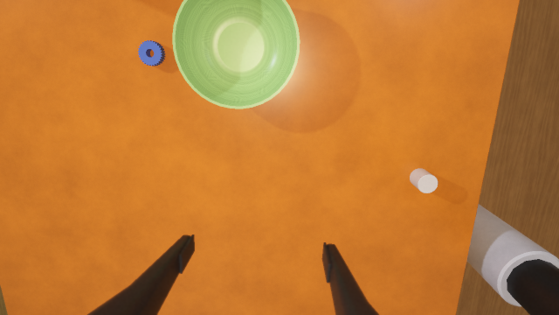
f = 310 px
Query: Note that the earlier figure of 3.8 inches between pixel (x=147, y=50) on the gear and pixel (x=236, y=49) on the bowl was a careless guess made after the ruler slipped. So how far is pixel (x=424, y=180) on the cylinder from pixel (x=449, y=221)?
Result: About 3.7 inches
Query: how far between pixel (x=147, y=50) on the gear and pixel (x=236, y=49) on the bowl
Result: About 4.2 inches
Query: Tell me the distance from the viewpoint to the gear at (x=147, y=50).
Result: About 14.5 inches
